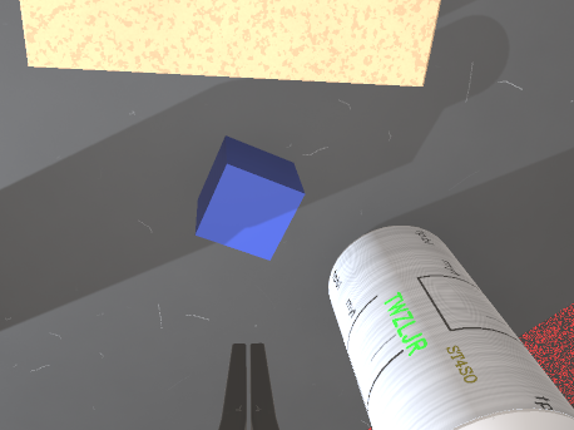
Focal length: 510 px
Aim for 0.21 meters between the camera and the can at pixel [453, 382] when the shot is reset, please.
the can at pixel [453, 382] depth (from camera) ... 0.167 meters.
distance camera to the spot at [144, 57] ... 0.144 meters.
